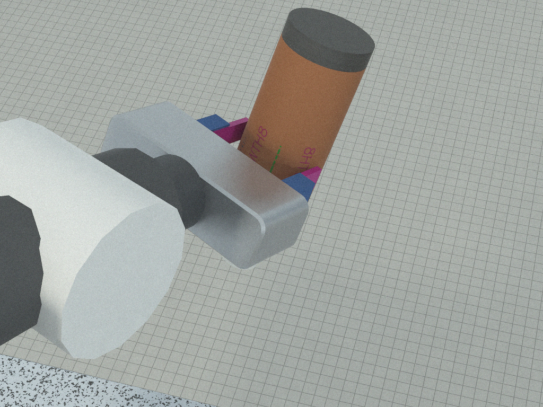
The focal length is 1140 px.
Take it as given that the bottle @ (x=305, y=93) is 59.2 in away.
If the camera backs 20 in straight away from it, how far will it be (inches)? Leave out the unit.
79.2
